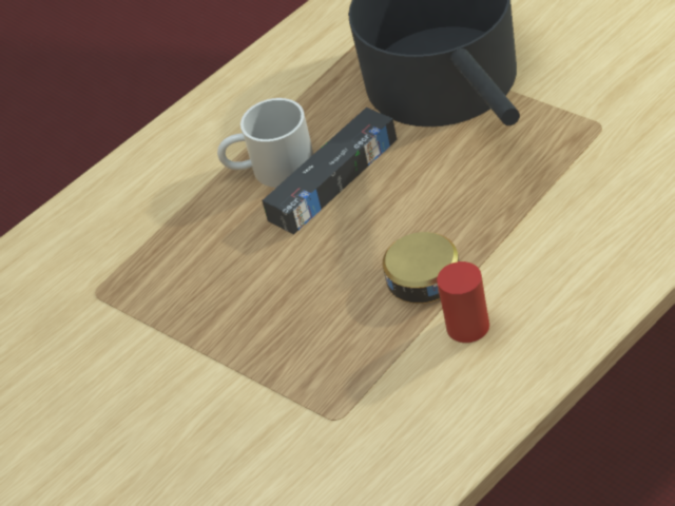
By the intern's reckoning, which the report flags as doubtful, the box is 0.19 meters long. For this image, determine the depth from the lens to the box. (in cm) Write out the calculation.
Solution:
Real span ≈ 19.7 cm
Edge pixels: (271, 223), (387, 117)
Apparent span = √((387 − 271)² + (223 − 117)²) = 157 px
Focal length ≈ 1670 px
Depth = focal length × real span / apparent span = 1670 × 19.7 / 157 = 209.5 cm
